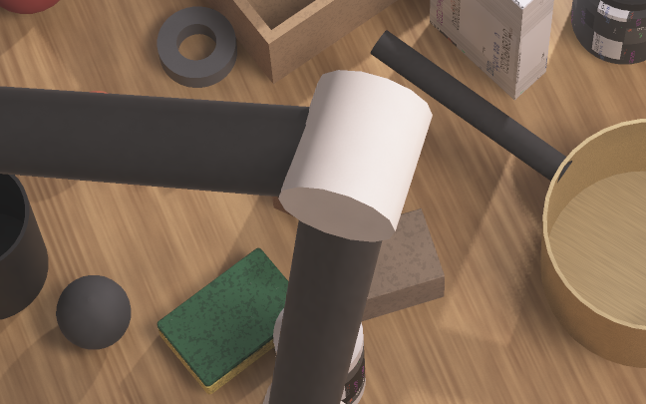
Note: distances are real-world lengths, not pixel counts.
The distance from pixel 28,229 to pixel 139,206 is 0.14 metres.
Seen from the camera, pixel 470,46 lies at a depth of 2.09 metres.
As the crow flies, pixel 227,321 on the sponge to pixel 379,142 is 0.75 metres.
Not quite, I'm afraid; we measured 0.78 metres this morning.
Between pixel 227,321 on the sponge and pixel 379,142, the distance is 0.78 metres.
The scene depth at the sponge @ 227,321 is 2.08 metres.
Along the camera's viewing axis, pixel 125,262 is 2.13 metres out.
